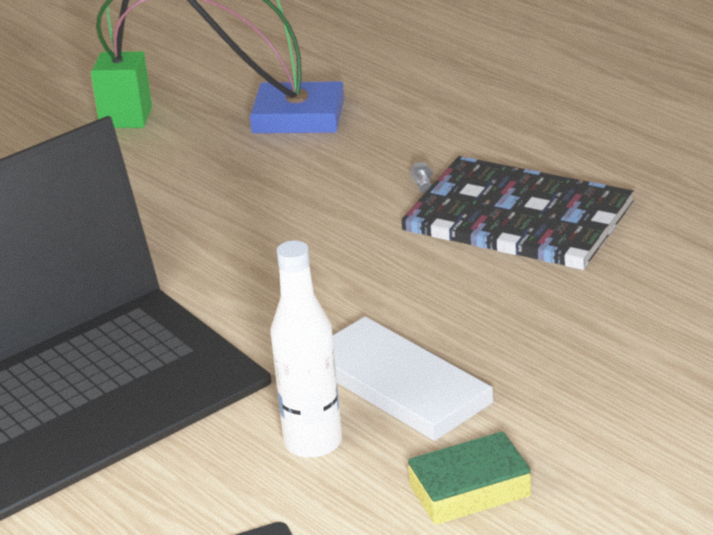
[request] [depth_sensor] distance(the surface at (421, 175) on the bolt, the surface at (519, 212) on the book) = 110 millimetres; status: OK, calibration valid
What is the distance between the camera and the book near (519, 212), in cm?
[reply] 173 centimeters
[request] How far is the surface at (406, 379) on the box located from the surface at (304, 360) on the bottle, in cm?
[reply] 13 centimeters
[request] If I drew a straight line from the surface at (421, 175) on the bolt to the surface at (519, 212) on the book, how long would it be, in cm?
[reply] 11 centimeters
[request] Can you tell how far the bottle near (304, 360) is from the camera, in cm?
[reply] 143 centimeters
